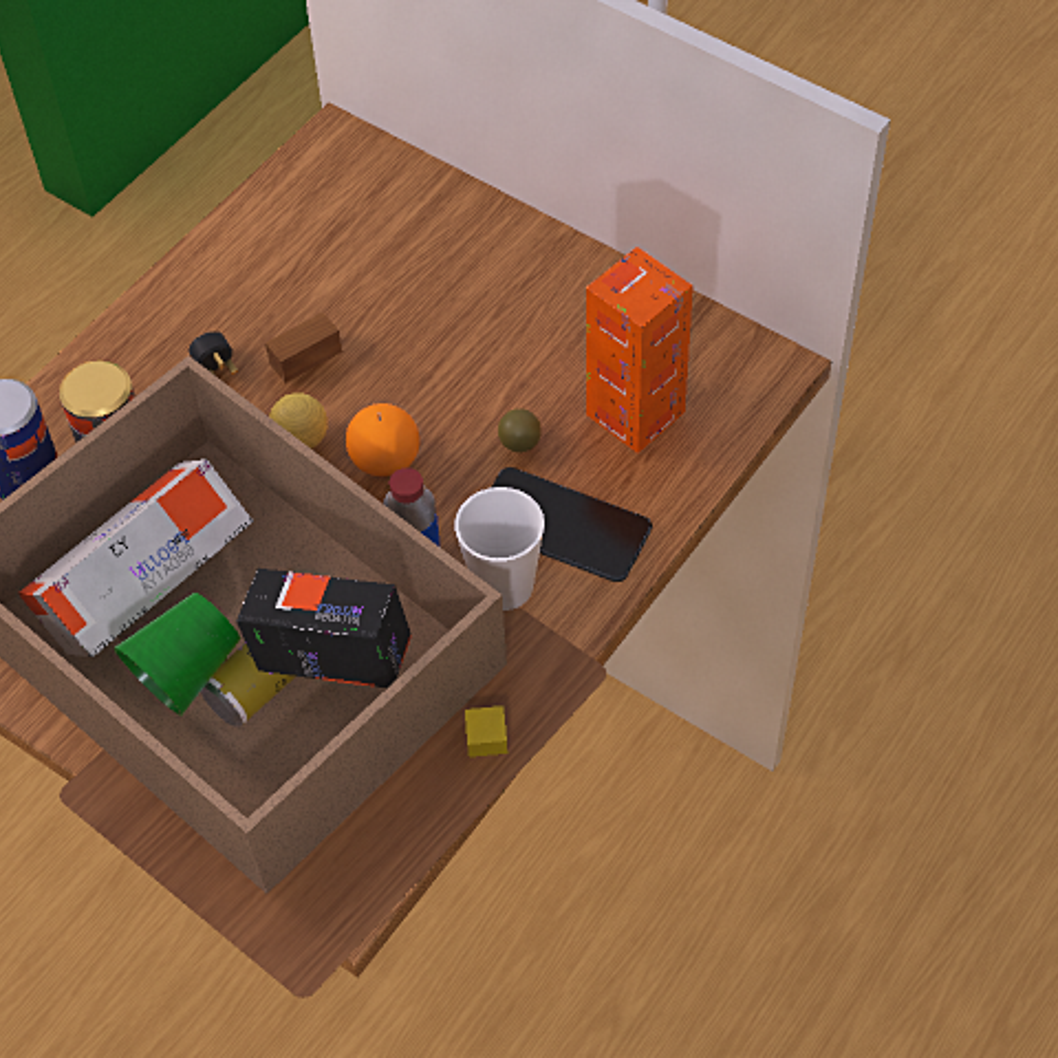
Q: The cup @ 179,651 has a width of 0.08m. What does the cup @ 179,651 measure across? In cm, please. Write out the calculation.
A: Physical size = 8.0 cm (your figure)
So the width is 8.0 cm.
